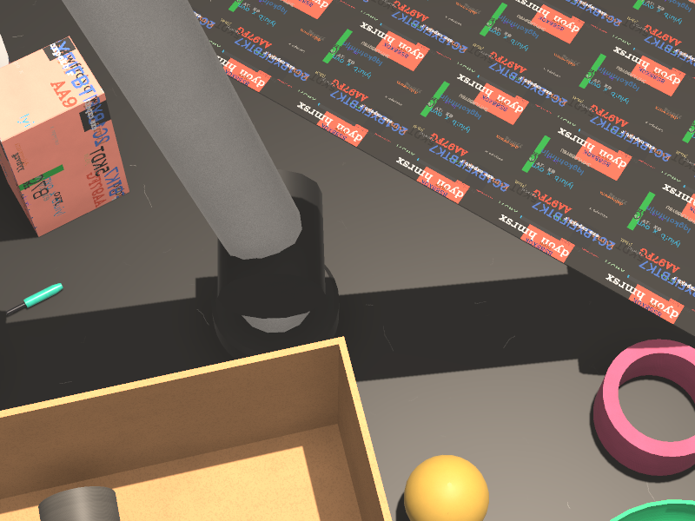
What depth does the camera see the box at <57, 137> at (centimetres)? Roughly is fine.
115 centimeters
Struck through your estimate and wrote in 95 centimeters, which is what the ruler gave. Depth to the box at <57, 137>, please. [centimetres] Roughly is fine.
95 centimeters
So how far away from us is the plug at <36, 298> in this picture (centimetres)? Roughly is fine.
101 centimeters
